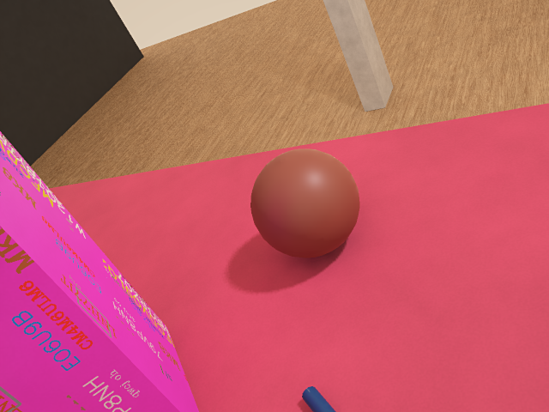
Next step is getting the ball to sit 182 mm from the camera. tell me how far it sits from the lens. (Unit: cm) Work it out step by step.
Physical size ≈ 4.1 cm
Edge pixels: (261, 170), (348, 236)
Size in the image = √((348 - 261)² + (236 - 170)²) = 109 px
Focal length ≈ 500 px
Distance = focal length · physical size / size in the image = 500 · 4.1 / 109 = 18.8 cm
